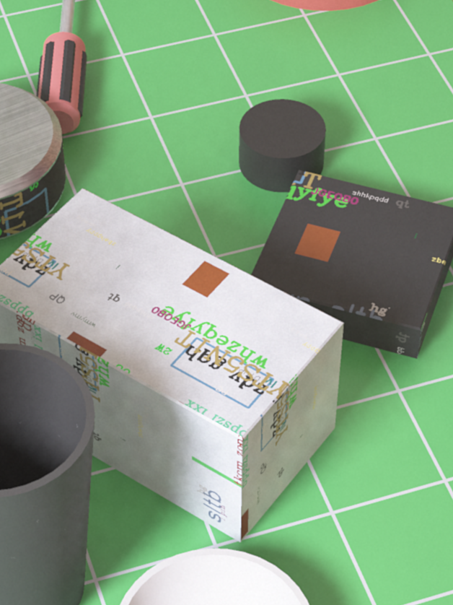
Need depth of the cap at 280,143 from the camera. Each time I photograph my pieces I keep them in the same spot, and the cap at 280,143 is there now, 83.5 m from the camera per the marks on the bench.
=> It looks closer to 83.5 centimetres, so I'd double-check that 83.5 m.
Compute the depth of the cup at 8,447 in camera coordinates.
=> 66.8 centimetres.
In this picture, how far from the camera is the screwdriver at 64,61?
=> 87.5 centimetres.
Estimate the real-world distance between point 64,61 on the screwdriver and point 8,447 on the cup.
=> 27.5 centimetres.
